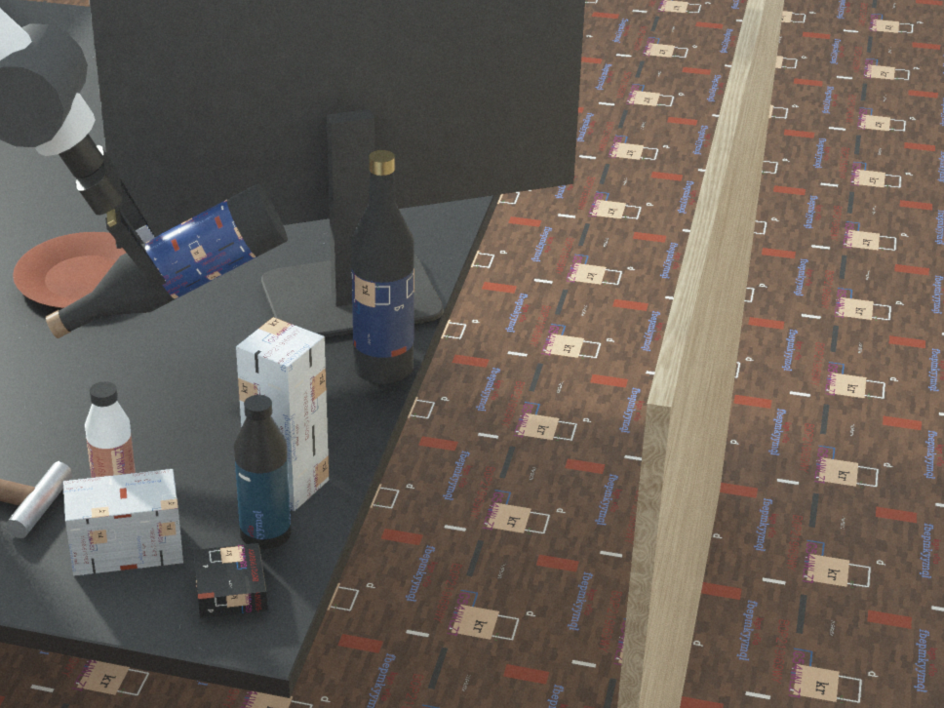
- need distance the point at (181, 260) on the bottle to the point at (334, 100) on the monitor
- About 0.3 metres
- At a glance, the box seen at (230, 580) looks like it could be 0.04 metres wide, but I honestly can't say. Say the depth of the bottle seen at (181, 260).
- About 2.14 metres
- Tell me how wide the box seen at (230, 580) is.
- About 0.07 metres
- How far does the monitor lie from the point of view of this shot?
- About 2.27 metres
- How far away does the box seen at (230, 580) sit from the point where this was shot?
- About 1.96 metres
